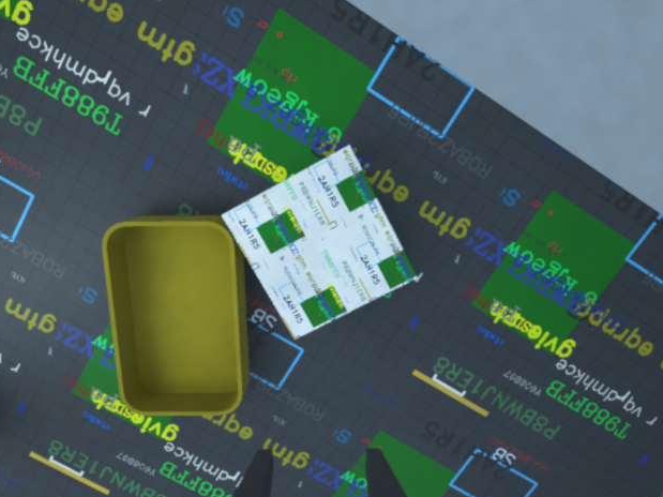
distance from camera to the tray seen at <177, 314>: 0.444 metres
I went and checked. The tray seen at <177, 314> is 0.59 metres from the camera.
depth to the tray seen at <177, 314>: 0.59 metres
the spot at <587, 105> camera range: 1.402 metres
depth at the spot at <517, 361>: 0.607 metres
